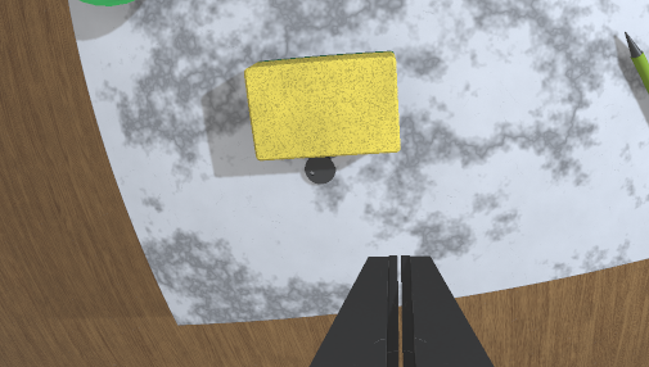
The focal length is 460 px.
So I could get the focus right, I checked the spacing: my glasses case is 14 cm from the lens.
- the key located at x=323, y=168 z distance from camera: 38.1 cm.
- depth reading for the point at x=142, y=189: 41.5 cm.
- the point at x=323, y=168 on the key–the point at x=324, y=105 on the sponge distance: 7.1 cm.
